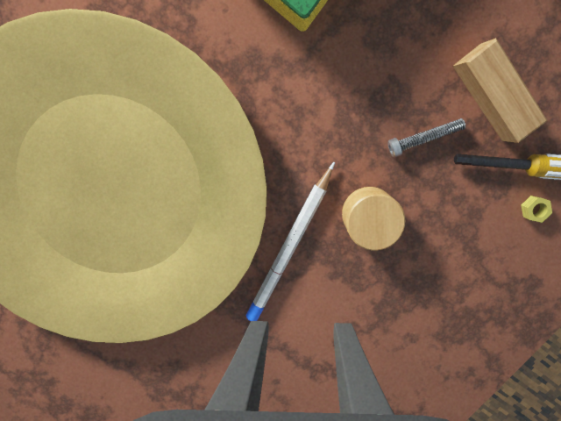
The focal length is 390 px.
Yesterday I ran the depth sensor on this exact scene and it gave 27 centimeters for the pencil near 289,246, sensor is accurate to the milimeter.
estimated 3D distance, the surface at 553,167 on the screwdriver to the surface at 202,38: 24 centimeters
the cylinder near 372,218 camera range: 24 centimeters
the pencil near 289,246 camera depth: 27 centimeters
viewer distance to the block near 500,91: 23 centimeters
